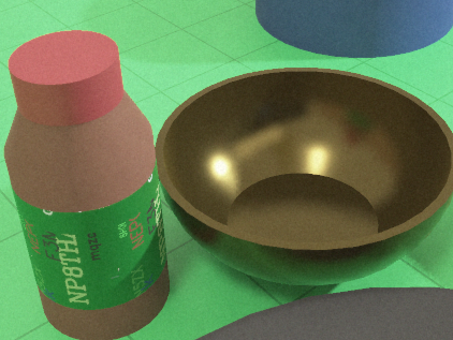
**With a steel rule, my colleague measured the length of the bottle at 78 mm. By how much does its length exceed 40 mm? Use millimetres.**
It works out to 38 mm.

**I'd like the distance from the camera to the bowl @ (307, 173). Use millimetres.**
That's 235 mm.

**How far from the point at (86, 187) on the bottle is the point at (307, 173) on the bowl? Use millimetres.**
I get 94 mm.

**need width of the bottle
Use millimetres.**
33 mm

